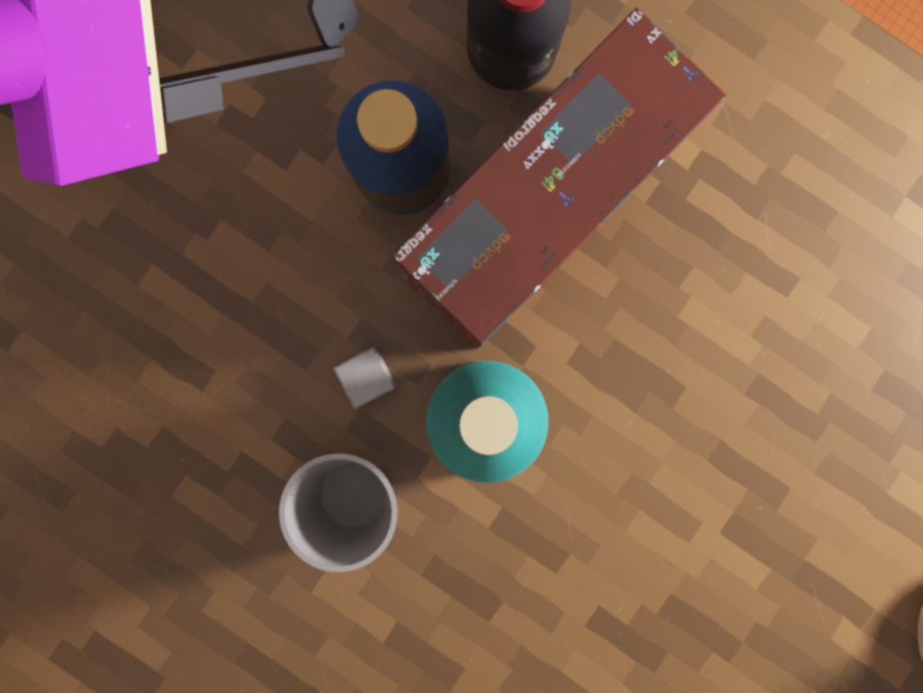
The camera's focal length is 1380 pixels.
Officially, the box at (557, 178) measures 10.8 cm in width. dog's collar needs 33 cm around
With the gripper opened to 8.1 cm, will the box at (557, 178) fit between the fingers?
No
